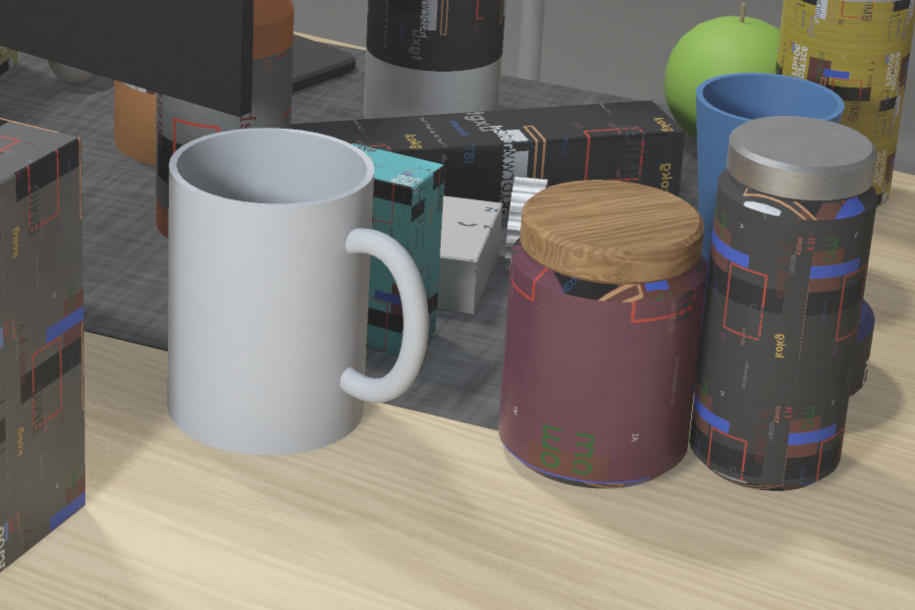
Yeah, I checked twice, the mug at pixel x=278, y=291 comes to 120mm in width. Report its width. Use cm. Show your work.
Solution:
Actual size = 12.0 cm (from the question)
No estimate is needed, so the answer is 12.0 cm.
